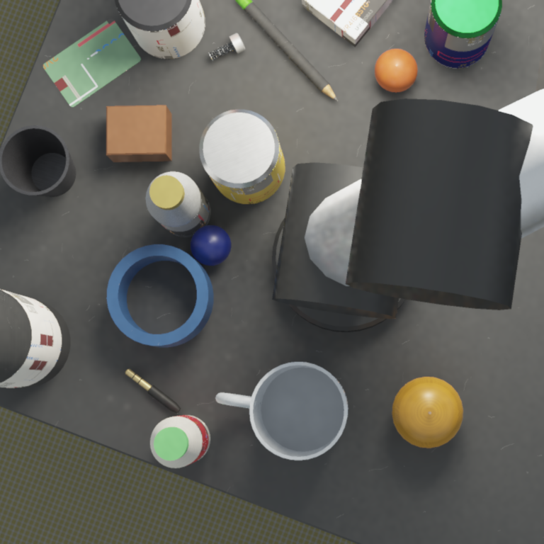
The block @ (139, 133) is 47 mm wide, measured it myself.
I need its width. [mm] 47 mm.
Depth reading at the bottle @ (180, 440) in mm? 883 mm.
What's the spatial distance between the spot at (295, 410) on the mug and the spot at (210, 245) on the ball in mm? 138 mm.
